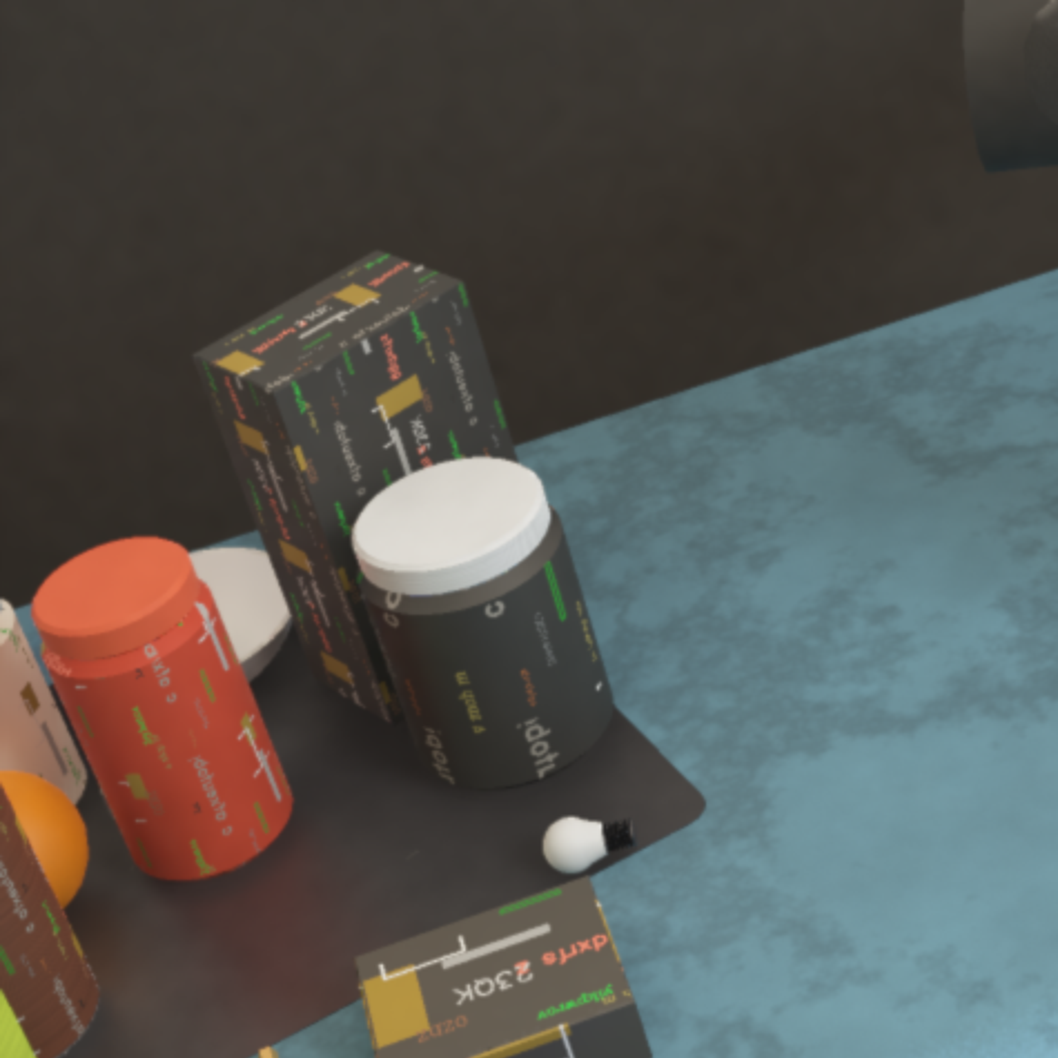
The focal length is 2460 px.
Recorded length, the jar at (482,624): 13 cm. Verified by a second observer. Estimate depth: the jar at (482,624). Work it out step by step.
True size ≈ 13.0 cm (your figure)
Endpoints: (430, 466), (535, 781)
Apparent size = √((535 - 430)² + (781 - 466)²) = 332 px
Depth = focal length × true size / apparent size = 2460 × 13.0 / 332 = 96.3 cm
